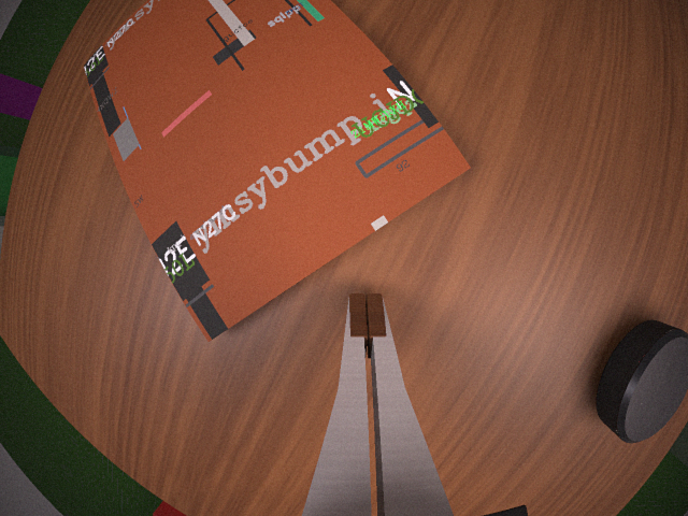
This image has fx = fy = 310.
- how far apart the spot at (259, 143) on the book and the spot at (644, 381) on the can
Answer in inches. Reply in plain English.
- 10.3in
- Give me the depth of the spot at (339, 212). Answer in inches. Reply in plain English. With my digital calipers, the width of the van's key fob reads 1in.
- About 5.7in.
